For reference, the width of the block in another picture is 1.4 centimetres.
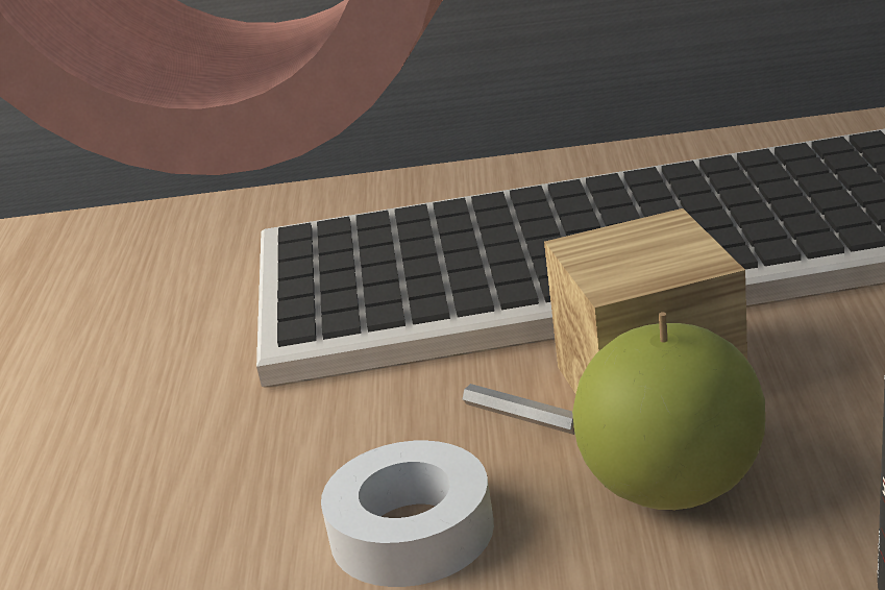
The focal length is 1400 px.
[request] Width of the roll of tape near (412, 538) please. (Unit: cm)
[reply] 5.6
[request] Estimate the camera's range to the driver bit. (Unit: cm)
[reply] 54.1
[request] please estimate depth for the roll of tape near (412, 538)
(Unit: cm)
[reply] 45.9
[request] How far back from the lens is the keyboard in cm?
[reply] 62.5
